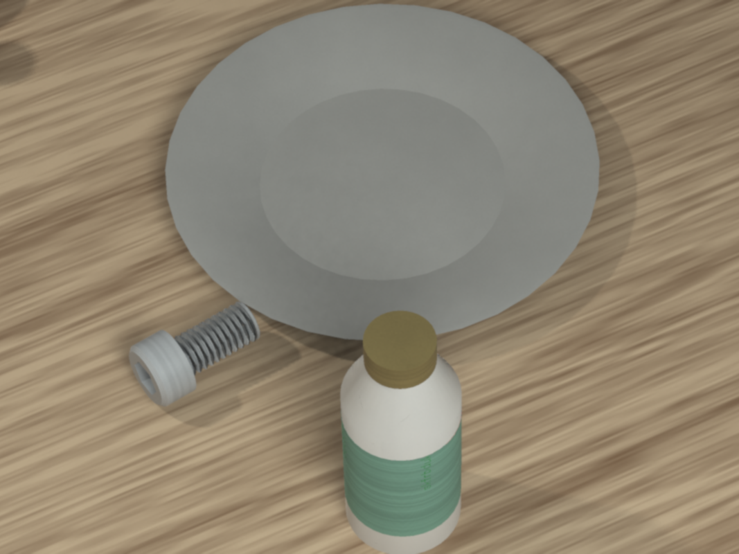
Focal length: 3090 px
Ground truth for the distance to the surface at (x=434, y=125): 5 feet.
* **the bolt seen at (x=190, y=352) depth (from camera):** 5 feet
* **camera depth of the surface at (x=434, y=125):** 5 feet
